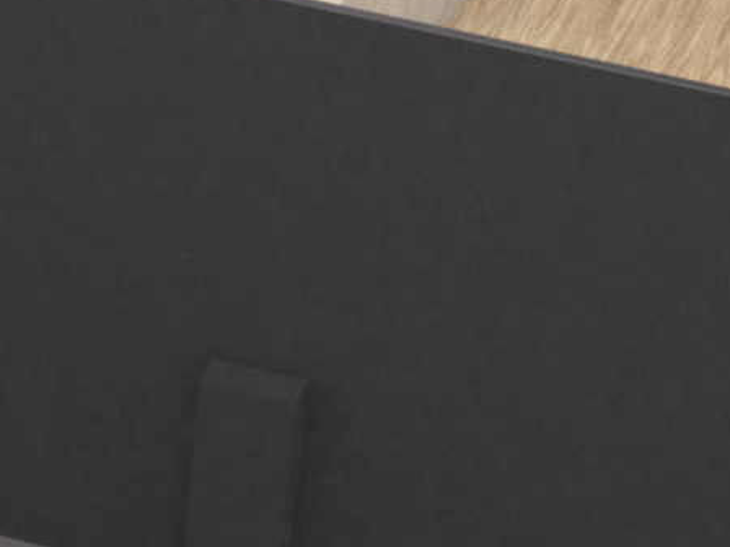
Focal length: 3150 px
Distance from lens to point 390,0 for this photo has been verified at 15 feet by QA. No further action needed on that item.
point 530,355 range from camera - 7 feet
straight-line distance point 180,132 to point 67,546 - 1 foot
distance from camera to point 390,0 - 15 feet
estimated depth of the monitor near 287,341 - 7 feet
